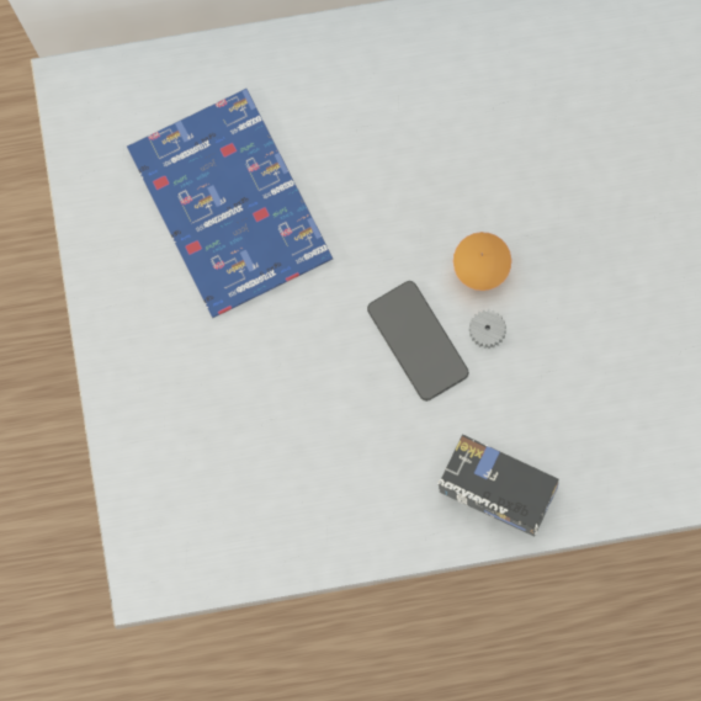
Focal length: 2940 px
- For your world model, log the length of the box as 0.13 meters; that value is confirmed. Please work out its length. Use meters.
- The true length of the box, not its pixel size, is 0.13 meters.
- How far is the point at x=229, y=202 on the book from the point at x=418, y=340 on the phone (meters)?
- The direct distance between the point at x=229, y=202 on the book and the point at x=418, y=340 on the phone works out to 0.29 meters.
